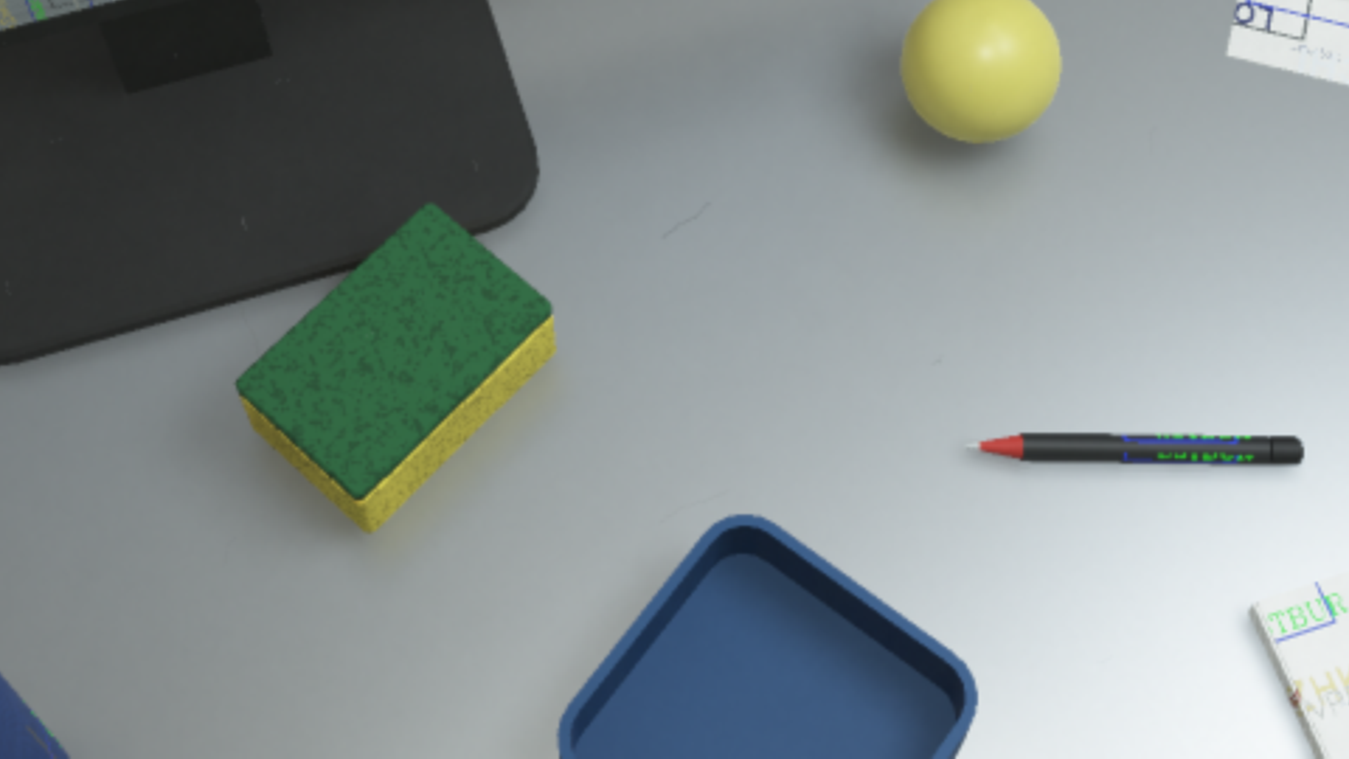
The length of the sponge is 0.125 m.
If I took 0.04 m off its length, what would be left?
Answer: 0.085 m
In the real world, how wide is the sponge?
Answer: 0.088 m
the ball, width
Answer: 0.072 m
